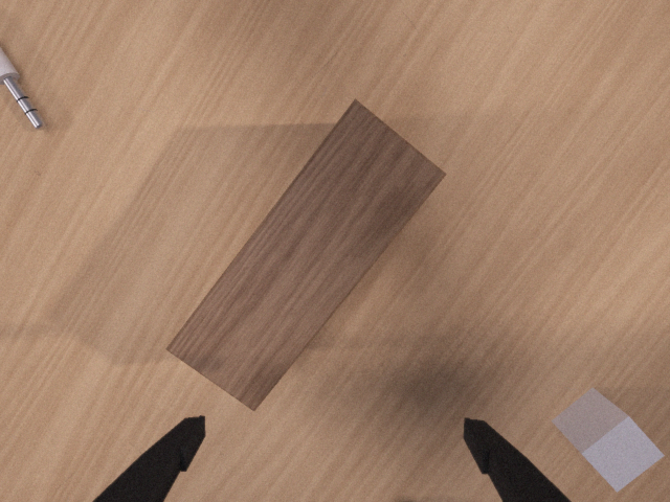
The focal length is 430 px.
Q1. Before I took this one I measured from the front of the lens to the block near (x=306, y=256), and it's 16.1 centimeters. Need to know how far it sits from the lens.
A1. 16.1 centimeters

